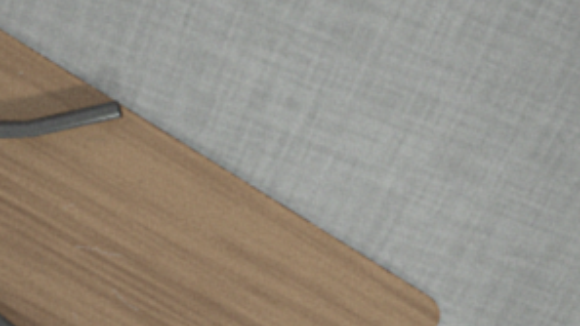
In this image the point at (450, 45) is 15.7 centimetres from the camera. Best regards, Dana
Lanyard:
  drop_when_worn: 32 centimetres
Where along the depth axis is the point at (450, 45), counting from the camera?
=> The camera is 15.7 centimetres from the point at (450, 45).
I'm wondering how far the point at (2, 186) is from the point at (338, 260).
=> 9 centimetres
